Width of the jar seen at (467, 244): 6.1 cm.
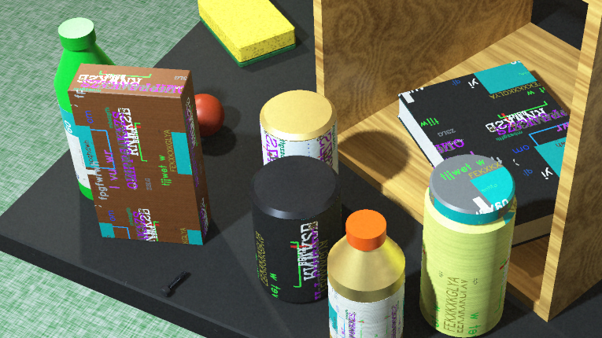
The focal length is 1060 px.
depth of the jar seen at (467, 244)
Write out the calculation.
True size = 6.1 cm (given)
Opposite edges: (422, 242), (510, 249)
Size in the image = √((510 - 422)² + (249 - 242)²) = 88 px
Depth = focal length × true size / size in the image = 1060 × 6.1 / 88 = 73.5 cm
